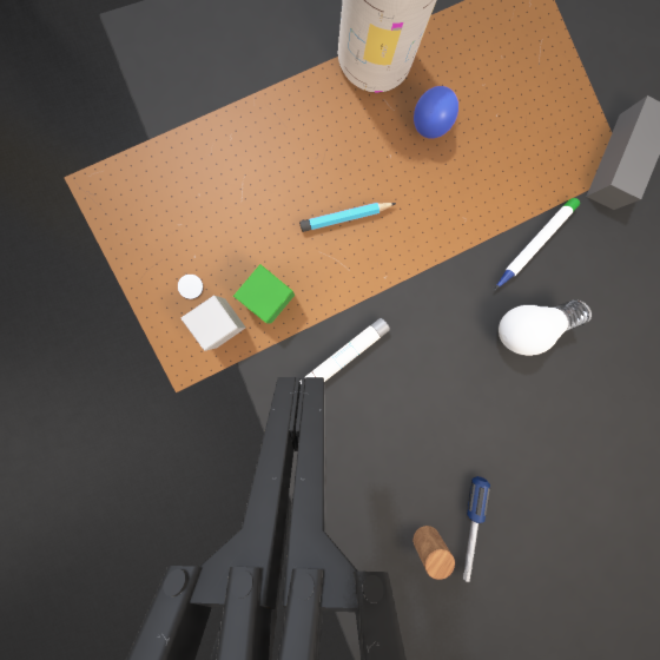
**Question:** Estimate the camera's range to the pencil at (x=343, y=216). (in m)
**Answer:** The distance between the lens and the pencil at (x=343, y=216) is 0.282 m.

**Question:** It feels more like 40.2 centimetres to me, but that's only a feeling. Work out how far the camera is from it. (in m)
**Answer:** The pencil at (x=343, y=216) is at a depth of 0.282 m.

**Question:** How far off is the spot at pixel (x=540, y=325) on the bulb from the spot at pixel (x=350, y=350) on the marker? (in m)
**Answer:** Taking depth into account, the spot at pixel (x=350, y=350) on the marker and the spot at pixel (x=540, y=325) on the bulb are 0.169 m apart.

